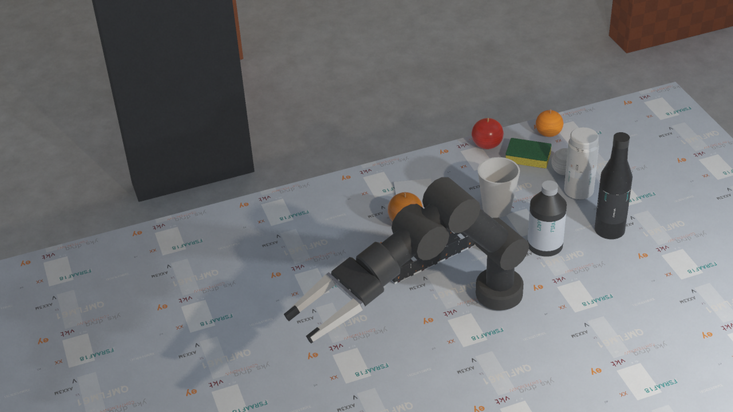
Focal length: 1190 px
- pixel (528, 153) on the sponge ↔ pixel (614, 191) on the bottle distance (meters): 0.3
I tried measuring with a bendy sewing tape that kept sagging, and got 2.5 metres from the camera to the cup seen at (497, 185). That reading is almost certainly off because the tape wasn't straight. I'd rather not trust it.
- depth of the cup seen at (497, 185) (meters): 2.33
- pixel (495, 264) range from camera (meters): 2.15
